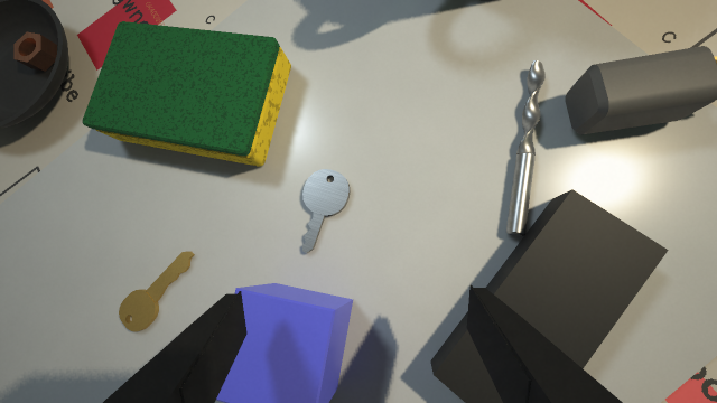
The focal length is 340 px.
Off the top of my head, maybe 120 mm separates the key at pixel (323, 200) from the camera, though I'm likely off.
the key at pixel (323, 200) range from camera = 168 mm.
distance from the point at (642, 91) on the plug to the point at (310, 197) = 147 mm.
